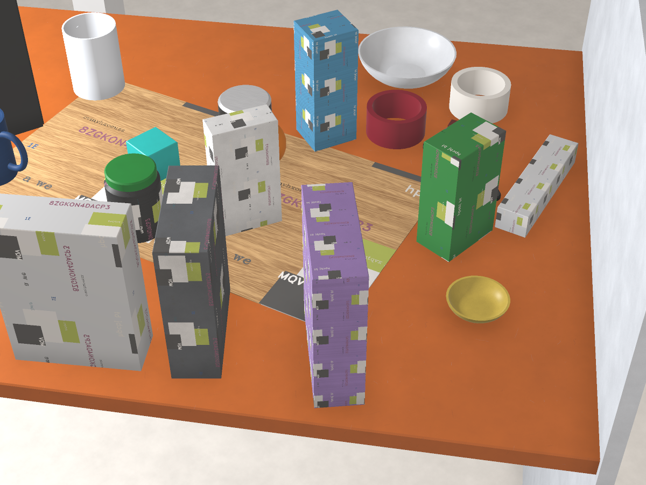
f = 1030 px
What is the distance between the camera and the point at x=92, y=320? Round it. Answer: 121 cm
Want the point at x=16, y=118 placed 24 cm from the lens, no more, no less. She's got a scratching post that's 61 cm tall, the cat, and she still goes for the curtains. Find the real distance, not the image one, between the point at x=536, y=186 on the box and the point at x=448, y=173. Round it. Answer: 21 cm
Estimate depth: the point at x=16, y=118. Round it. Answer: 161 cm
